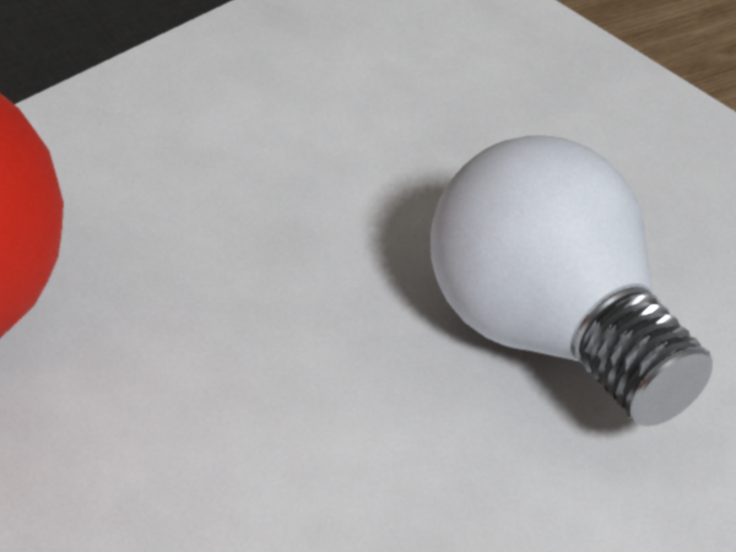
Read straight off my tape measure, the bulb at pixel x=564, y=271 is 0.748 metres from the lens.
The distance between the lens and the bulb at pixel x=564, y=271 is 0.748 metres.
